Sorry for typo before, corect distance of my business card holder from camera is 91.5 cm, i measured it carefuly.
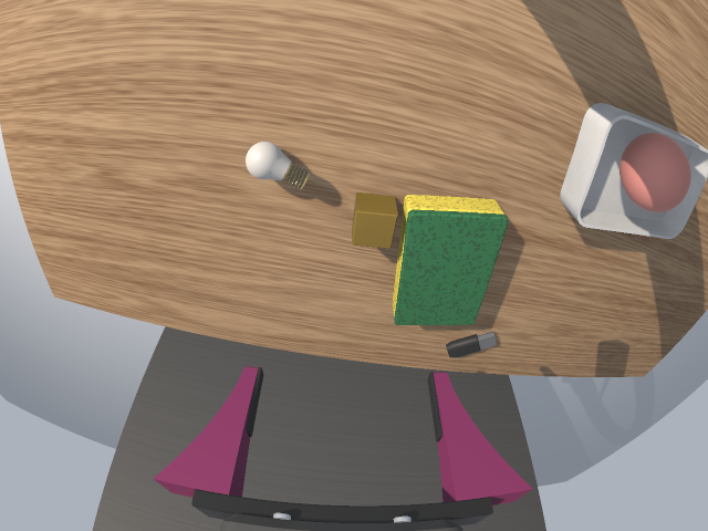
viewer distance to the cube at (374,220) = 21.8 cm
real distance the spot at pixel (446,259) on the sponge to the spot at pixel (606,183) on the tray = 14.4 cm
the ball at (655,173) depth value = 16 cm
